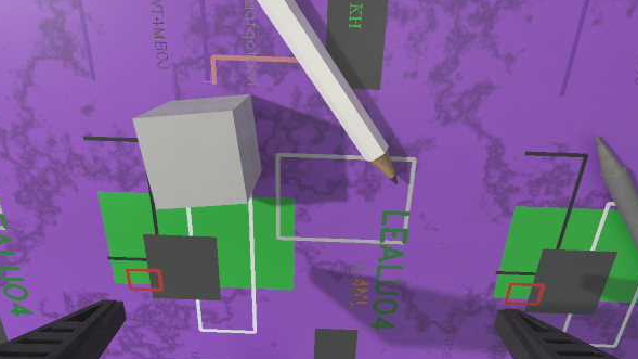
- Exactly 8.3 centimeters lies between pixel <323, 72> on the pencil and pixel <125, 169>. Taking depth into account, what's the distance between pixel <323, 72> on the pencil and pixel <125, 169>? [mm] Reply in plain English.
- Straight line: 83 mm.
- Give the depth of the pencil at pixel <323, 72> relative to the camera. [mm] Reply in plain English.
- Depth: 117 mm.
